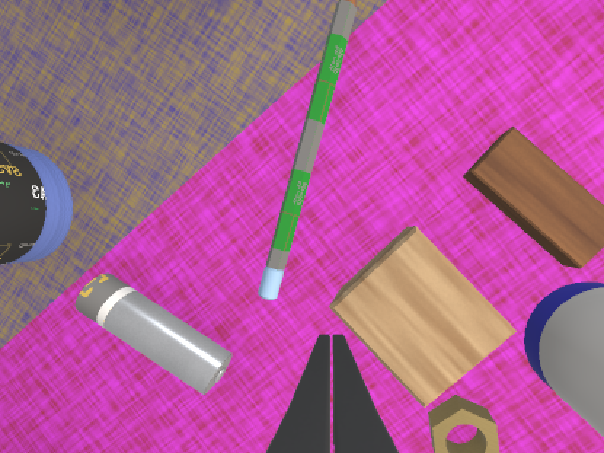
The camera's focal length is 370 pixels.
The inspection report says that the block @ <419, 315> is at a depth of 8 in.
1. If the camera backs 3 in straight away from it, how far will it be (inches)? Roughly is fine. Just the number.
11
